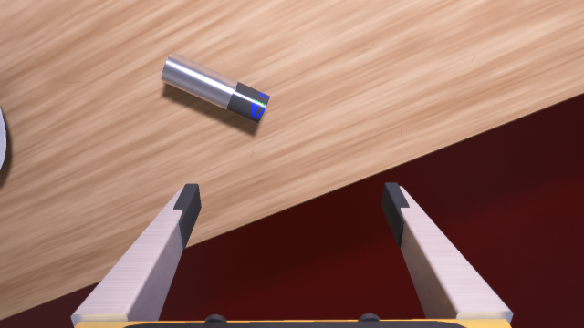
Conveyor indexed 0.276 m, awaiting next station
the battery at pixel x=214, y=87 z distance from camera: 0.246 m
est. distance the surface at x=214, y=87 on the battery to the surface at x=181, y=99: 0.039 m
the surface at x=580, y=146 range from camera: 1.109 m
